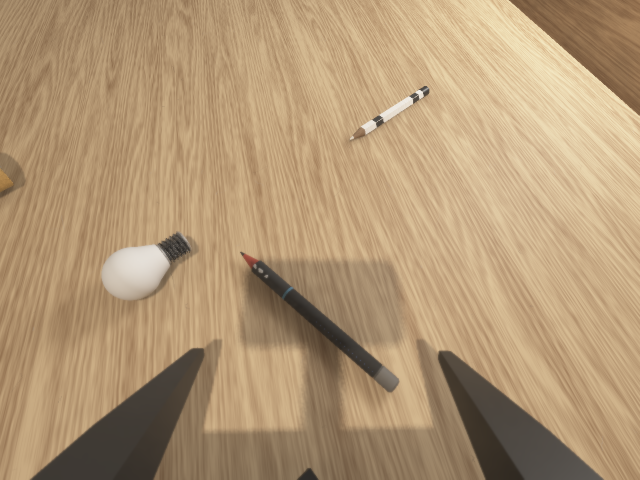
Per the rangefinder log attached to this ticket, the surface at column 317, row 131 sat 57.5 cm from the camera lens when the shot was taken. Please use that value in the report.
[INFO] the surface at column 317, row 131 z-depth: 57.5 cm
